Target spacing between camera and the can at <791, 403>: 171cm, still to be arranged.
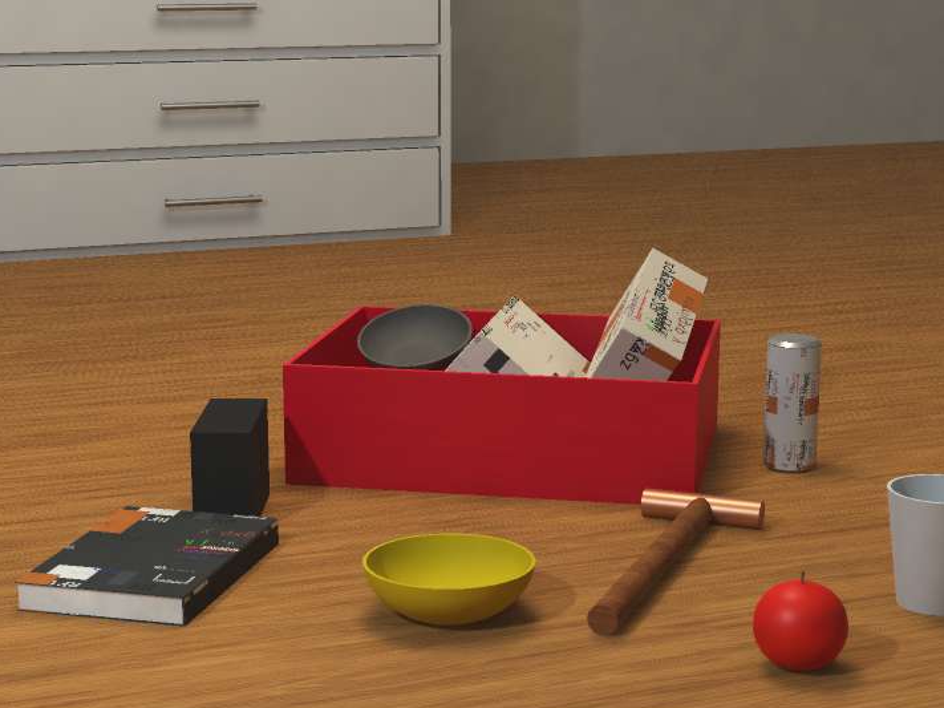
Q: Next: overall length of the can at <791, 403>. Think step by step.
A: Depth ≈ 191.1 cm
Endpoints: (789, 473), (795, 334)
Size in pixels = √((795 - 789)² + (473 - 334)²) = 139 px
Focal length ≈ 1920 px
Physical size = depth × size in pixels / focal length = 191.1 × 139 / 1920 = 13.8 cm
